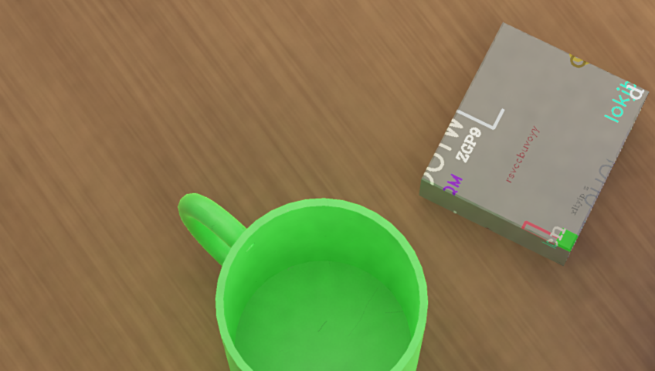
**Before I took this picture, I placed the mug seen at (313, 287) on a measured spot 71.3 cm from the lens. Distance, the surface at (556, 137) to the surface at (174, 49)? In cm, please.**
14.3 cm.

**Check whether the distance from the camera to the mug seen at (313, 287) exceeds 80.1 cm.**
No.

